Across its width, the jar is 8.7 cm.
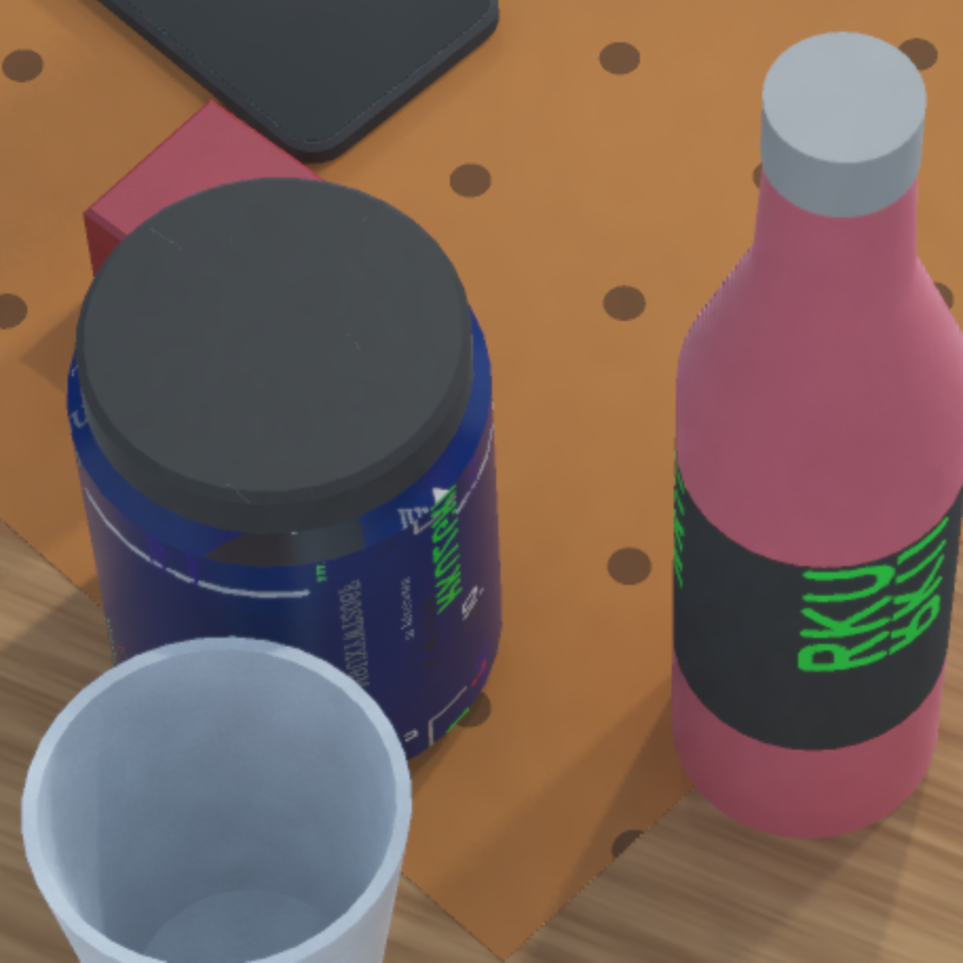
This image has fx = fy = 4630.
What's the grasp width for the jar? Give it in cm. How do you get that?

Actual size ≈ 8.7 cm (from the question)
So the width is 8.7 cm.
